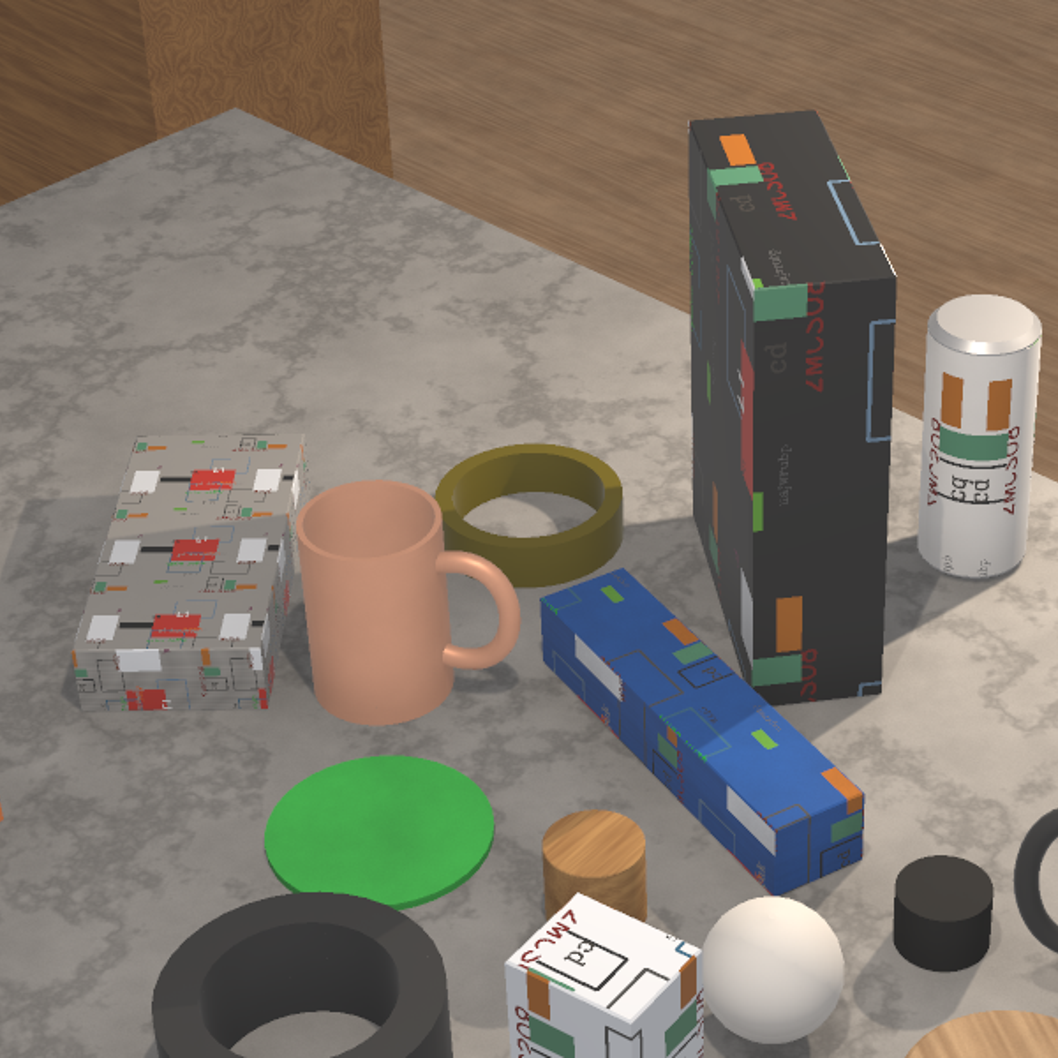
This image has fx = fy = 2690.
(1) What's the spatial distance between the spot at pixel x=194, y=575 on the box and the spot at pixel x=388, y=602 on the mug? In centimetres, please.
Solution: 12.5 centimeters.
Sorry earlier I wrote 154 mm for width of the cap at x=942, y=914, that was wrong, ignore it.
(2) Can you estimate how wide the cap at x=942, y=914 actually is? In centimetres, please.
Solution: 3.9 centimeters.
